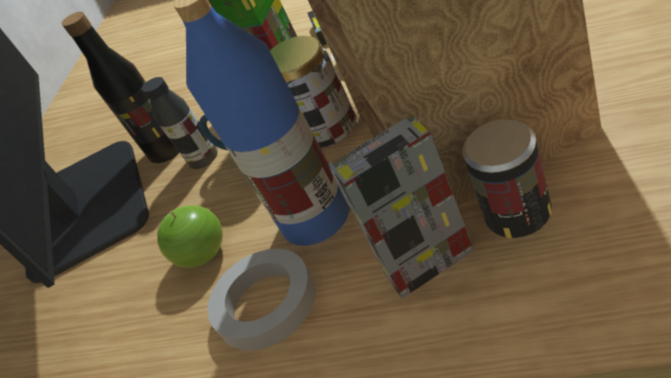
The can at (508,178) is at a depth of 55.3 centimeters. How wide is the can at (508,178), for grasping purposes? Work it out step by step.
Distance: about 55.3 cm (your figure)
Endpoints: (475, 190), (542, 167)
Size in pixels = sqrt((542 - 475)^2 + (190 - 167)^2) = 71 px
Focal length: about 720 px
Real size = distance * size in pixels / focal length = 55.3 * 71 / 720 = 5.5 cm
